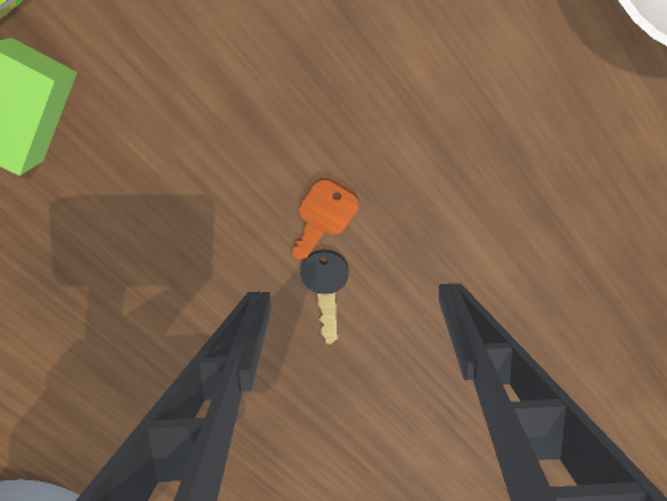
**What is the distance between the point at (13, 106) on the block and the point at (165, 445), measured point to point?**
About 17.8 cm, straight-line.

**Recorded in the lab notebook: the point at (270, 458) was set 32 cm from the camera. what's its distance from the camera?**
The stated value is 32 cm.

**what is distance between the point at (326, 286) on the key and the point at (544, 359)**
I get 11.9 cm.

